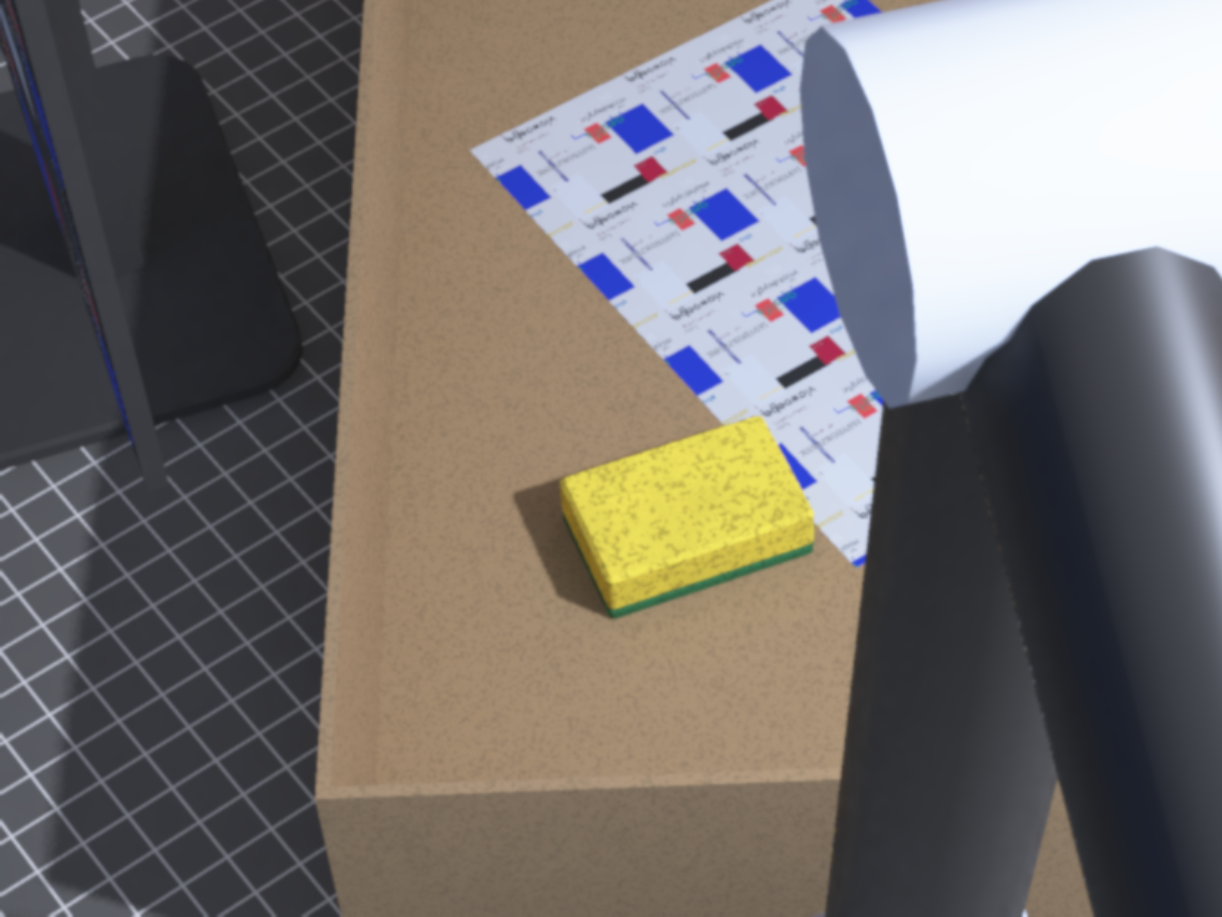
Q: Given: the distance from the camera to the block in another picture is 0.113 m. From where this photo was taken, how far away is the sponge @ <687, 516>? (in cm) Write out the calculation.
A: Physical size ≈ 6.2 cm
Opposite edges: (665, 445), (712, 586)
Apparent size = sqrt((712 - 665)^2 + (586 - 445)^2) = 149 px
Focal length ≈ 2930 px
Distance = focal length * physical size / apparent size = 2930 * 6.2 / 149 = 121.9 cm
